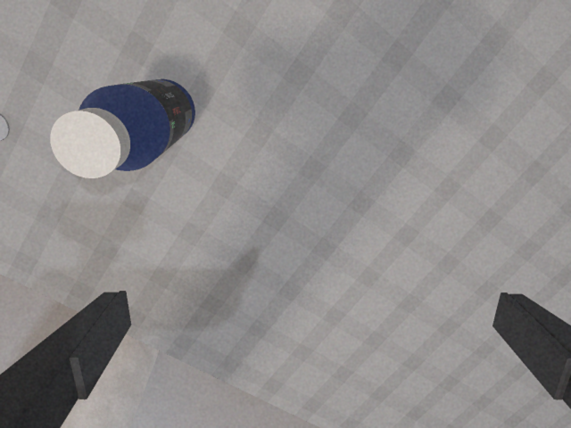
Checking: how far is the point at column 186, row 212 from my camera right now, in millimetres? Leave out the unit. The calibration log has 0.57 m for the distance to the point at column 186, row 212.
570
